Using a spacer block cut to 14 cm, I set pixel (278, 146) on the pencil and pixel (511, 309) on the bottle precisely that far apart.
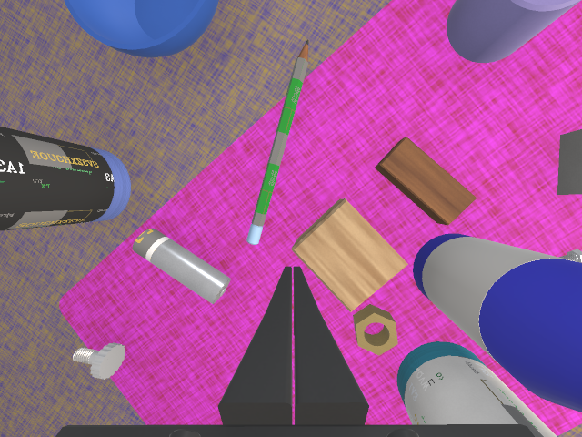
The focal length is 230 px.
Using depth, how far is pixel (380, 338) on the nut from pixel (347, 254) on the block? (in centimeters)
I get 7.9 cm.
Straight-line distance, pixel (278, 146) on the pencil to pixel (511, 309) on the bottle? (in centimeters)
Straight line: 14 cm.
